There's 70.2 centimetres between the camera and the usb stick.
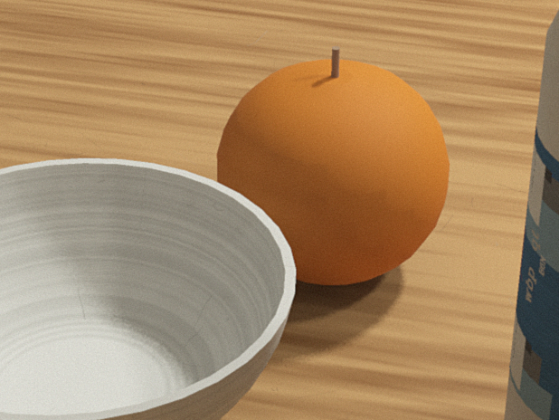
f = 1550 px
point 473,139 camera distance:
60.2 centimetres
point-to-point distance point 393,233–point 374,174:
2.2 centimetres
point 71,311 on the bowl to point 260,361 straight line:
9.7 centimetres
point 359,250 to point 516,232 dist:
8.5 centimetres
